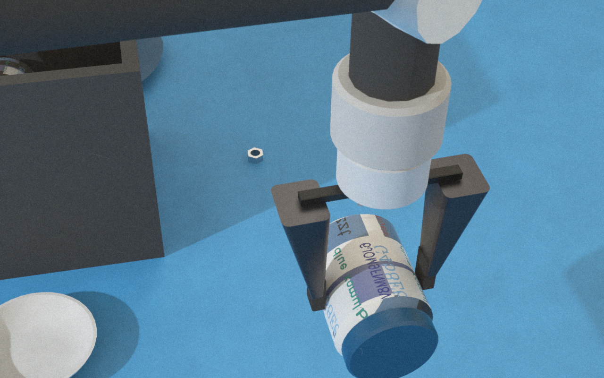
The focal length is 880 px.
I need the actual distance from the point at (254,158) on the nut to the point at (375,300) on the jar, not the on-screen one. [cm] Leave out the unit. 41.7
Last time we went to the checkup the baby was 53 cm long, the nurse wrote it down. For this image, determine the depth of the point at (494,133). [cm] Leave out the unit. 100.2
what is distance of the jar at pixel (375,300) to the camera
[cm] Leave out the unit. 56.1
